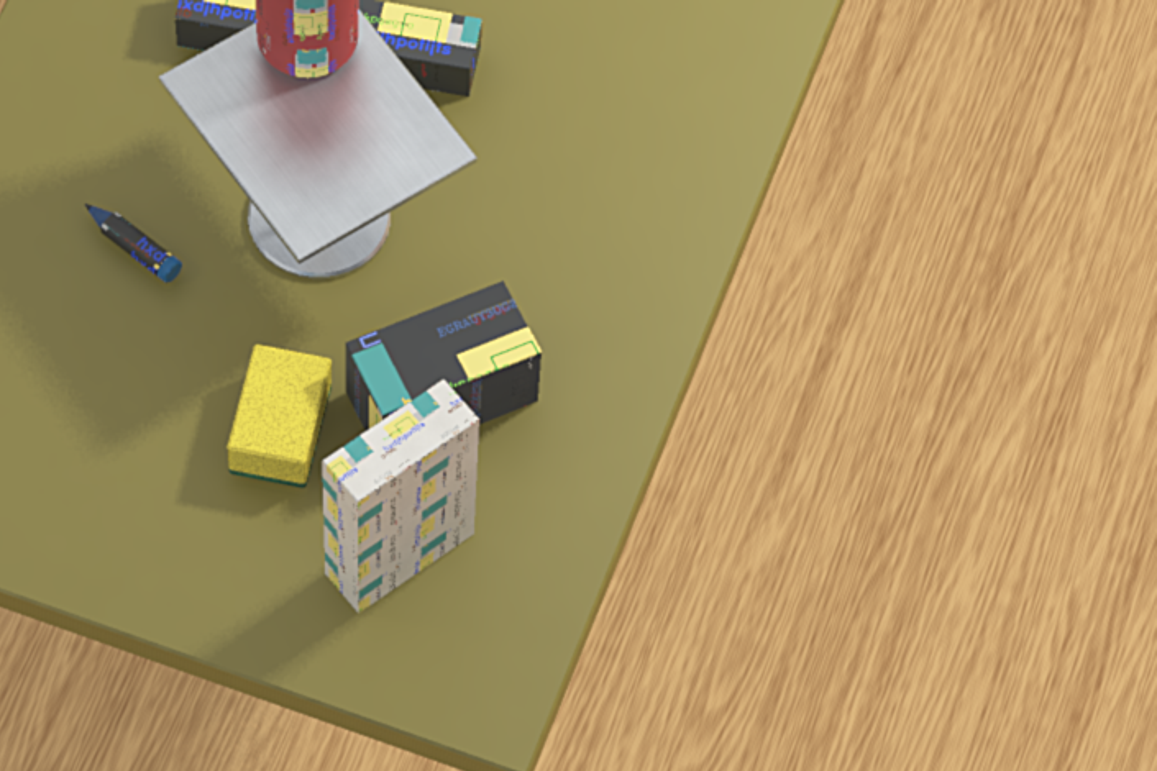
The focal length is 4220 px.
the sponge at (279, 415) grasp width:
0.06 m
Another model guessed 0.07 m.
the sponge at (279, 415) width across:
0.06 m
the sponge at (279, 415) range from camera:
2.93 m
